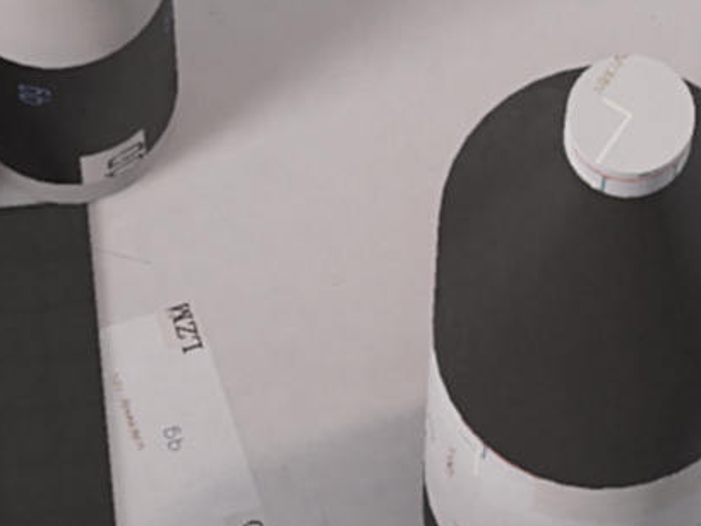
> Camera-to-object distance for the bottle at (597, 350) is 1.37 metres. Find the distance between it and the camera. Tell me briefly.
Depth: 1.37 metres.
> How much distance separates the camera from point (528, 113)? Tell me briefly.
The depth is 1.38 metres.
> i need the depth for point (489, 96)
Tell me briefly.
The depth is 1.66 metres.
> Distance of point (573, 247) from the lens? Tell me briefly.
The depth is 1.35 metres.
